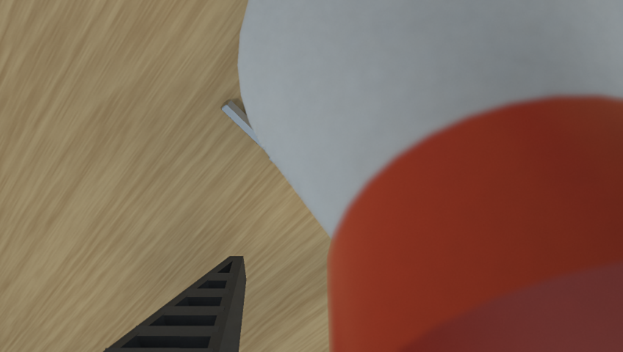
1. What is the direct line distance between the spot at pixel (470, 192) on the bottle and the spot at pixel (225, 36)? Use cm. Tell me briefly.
About 16.7 centimeters, straight-line.
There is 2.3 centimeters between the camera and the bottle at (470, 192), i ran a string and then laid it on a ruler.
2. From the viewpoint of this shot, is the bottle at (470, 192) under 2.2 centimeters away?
no
